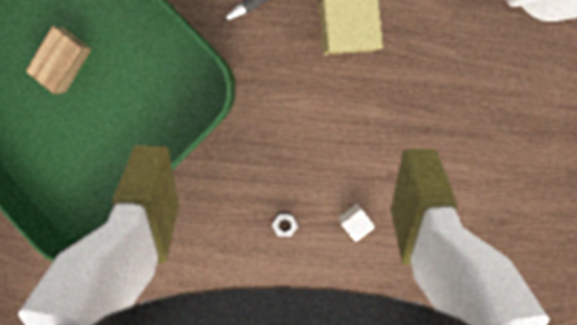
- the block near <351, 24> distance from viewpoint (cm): 34.1
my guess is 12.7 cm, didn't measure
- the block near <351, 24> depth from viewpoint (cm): 34.1
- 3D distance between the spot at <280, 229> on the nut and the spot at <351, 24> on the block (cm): 18.6
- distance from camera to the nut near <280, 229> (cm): 40.6
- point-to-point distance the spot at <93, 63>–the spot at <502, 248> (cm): 42.8
